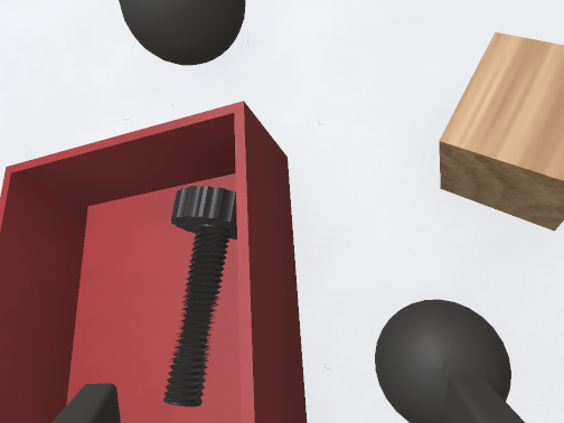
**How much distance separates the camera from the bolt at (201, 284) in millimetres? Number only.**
177

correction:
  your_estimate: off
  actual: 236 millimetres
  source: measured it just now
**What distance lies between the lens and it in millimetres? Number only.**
236

